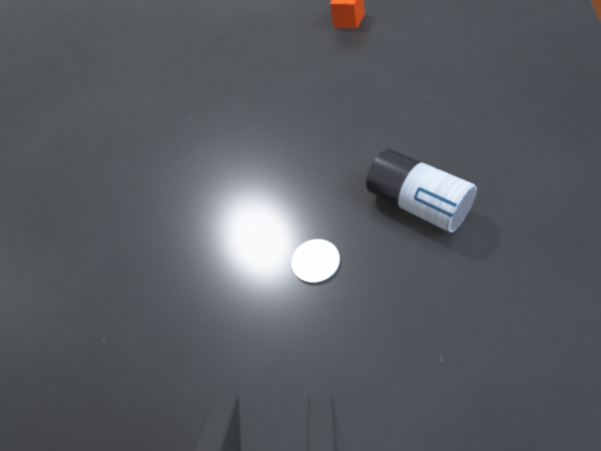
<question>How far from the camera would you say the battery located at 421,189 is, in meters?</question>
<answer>0.21 m</answer>
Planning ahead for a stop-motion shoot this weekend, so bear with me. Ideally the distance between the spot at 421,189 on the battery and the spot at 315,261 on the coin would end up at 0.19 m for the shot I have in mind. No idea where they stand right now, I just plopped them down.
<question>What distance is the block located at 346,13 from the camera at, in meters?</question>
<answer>0.335 m</answer>
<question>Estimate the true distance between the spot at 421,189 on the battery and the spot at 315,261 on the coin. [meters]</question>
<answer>0.065 m</answer>
